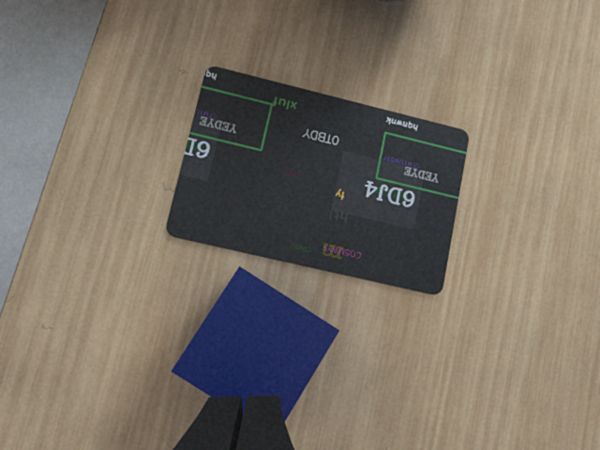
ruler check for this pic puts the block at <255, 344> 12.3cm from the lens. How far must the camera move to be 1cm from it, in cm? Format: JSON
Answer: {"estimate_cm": 11.3}
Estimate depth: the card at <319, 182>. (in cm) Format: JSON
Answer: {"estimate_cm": 15.8}
